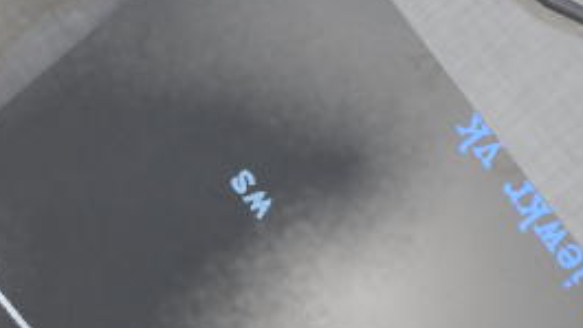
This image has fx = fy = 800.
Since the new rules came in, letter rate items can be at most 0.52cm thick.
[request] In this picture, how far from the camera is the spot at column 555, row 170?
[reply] 26cm.
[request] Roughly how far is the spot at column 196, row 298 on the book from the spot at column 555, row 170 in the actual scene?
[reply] 11.7cm.
